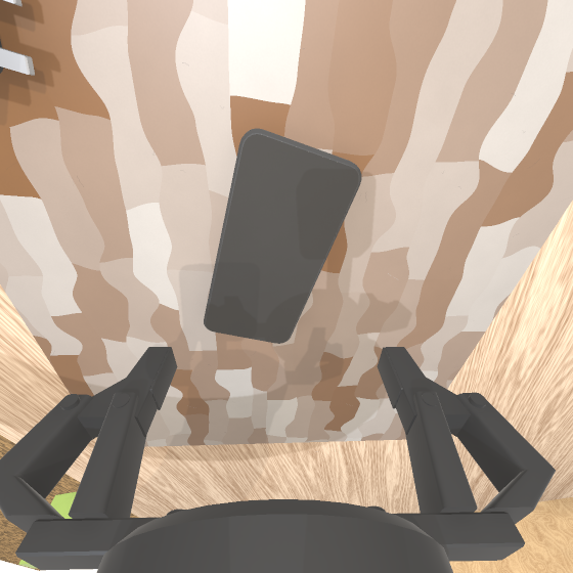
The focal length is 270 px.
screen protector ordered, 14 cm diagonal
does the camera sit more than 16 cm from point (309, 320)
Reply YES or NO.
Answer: YES
